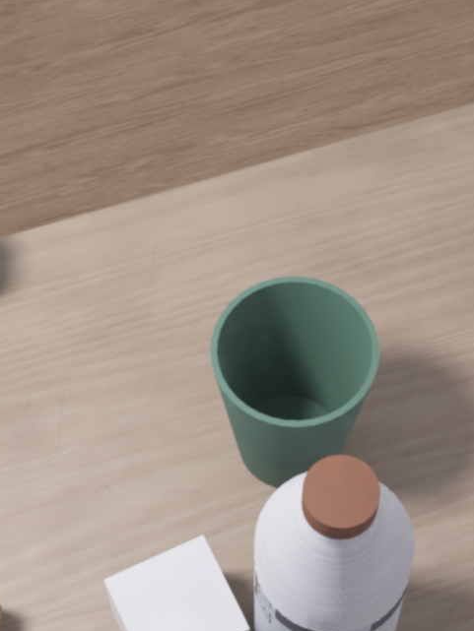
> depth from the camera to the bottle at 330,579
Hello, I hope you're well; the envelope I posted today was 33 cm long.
63.2 cm
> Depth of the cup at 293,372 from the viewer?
81 cm
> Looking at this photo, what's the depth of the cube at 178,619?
72.5 cm
